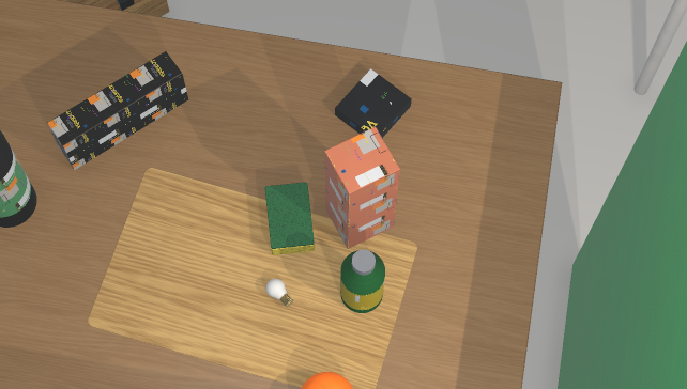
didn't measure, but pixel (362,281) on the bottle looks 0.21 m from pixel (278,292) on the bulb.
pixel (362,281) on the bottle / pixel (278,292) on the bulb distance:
0.14 m.
